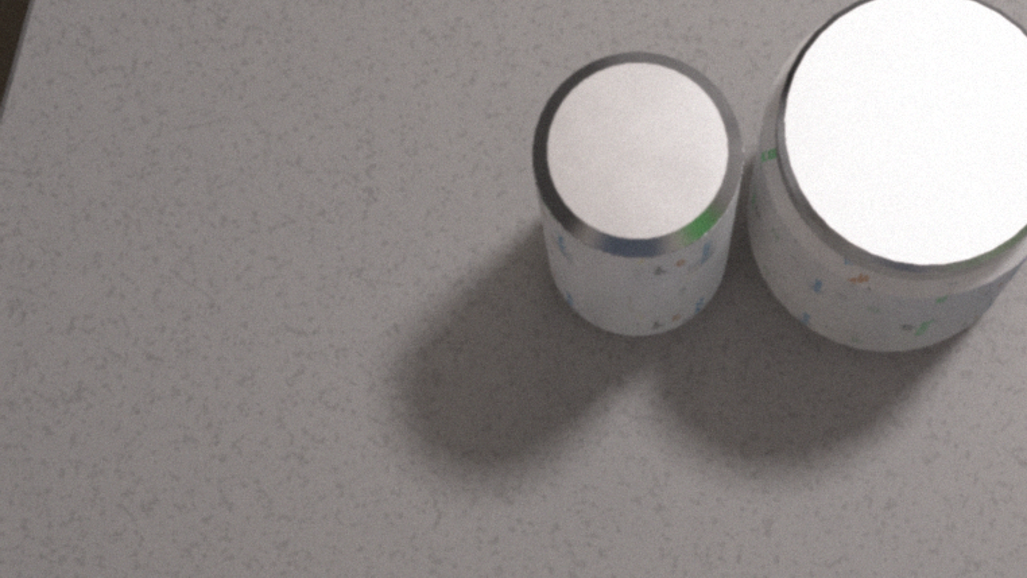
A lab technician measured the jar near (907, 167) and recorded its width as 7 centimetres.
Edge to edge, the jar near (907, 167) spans 7 centimetres.
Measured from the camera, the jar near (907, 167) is 59.9 centimetres away.
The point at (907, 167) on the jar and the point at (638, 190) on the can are 6.1 centimetres apart.
